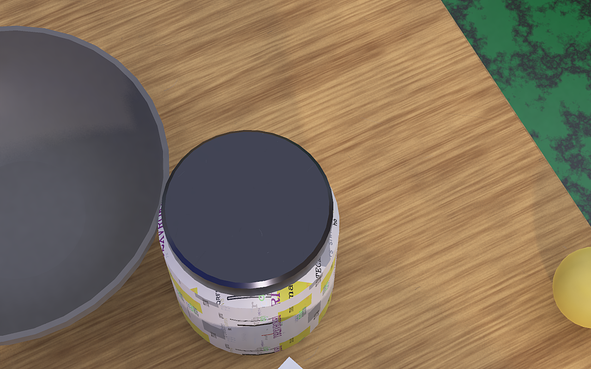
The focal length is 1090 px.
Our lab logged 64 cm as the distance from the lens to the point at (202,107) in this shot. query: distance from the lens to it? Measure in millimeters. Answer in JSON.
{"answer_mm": 640}
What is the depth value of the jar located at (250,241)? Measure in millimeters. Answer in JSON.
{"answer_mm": 490}
